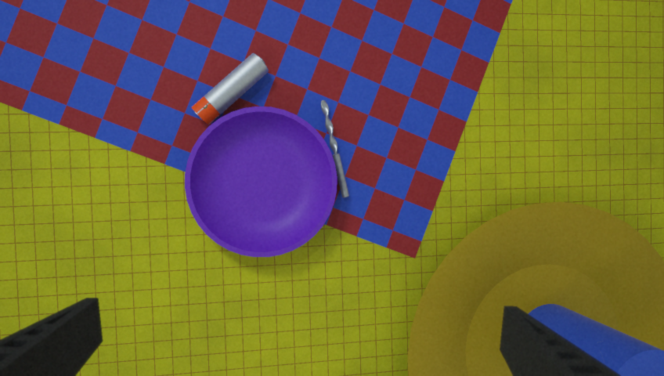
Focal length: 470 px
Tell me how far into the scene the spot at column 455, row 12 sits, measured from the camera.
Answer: Around 31.5 cm.
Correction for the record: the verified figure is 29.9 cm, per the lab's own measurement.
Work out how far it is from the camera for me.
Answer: 29.9 cm.
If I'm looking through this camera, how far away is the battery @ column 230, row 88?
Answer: Around 26.7 cm.
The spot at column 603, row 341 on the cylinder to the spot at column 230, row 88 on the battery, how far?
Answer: Around 24.1 cm.
